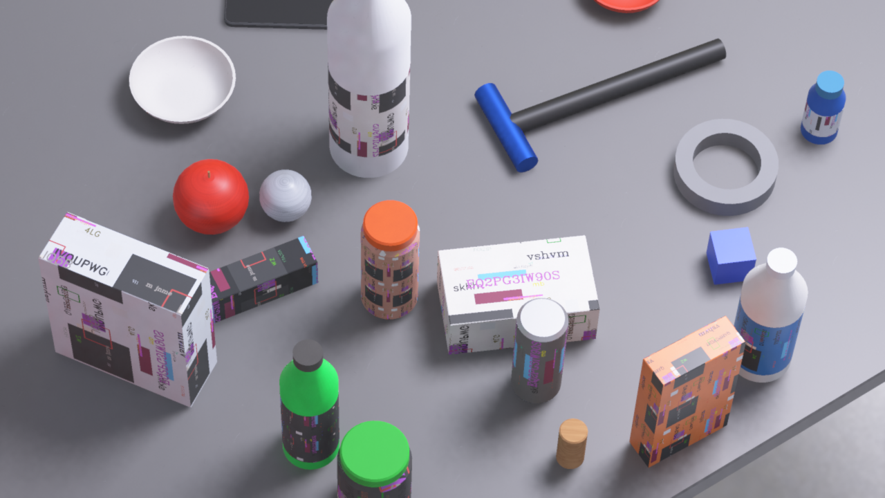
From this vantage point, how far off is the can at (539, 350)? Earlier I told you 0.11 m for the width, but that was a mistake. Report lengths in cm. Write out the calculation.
True size ≈ 5.2 cm
Endpoints: (513, 347), (564, 353)
Size in pixels = √((564 - 513)² + (353 - 347)²) = 51 px
Focal length ≈ 2760 px
Distance from the camera = focal length · true size / size in pixels = 2760 · 5.2 / 51 = 281.4 cm
